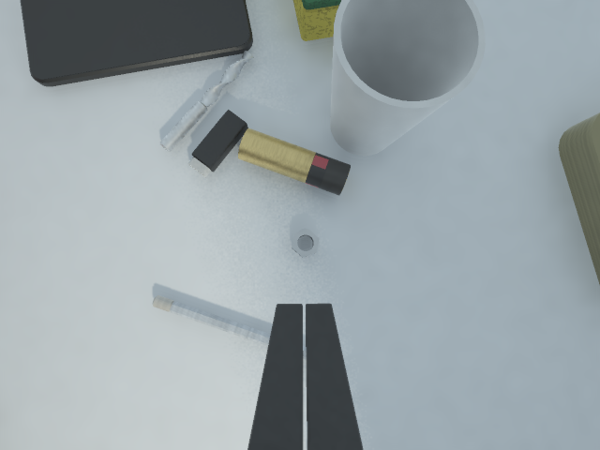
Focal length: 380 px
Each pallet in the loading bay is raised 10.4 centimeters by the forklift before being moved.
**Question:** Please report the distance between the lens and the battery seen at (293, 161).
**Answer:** 23.3 centimeters.

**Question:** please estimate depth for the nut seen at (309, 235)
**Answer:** 24 centimeters.

